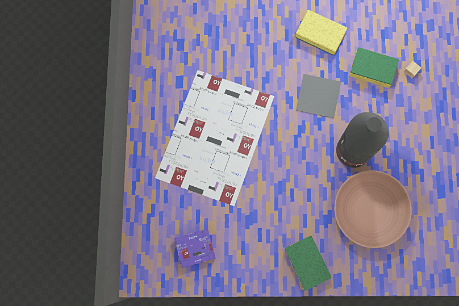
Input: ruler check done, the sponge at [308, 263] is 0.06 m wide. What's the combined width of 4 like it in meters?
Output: 0.24 m
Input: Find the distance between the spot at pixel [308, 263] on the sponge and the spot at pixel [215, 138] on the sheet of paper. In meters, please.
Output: 0.33 m
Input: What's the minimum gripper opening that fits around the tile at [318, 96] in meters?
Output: 0.08 m
